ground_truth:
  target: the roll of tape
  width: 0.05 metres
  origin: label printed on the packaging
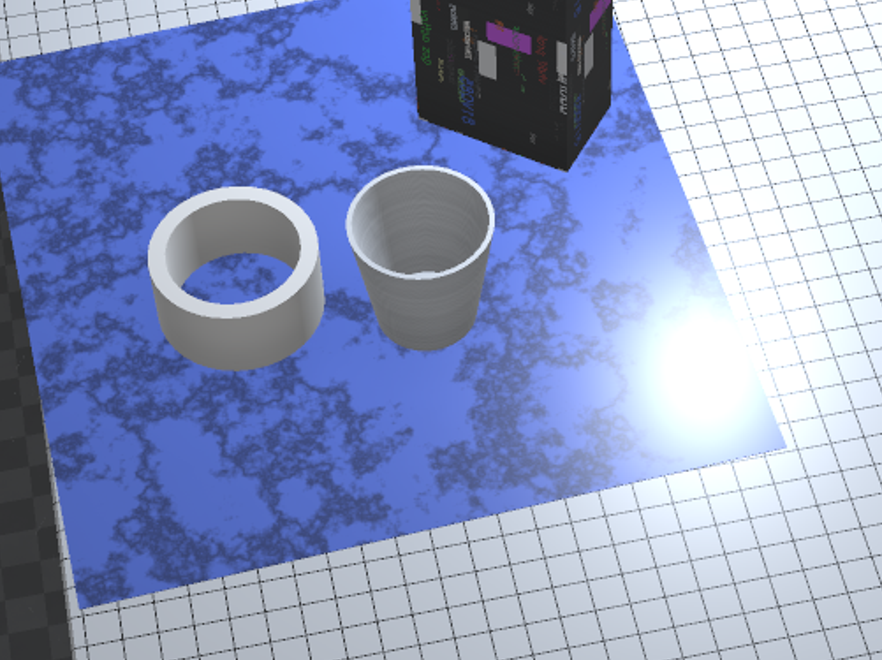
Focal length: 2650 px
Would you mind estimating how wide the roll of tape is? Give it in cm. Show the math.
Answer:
Real size = 5.0 cm (your figure)
So the width is 5.0 cm.
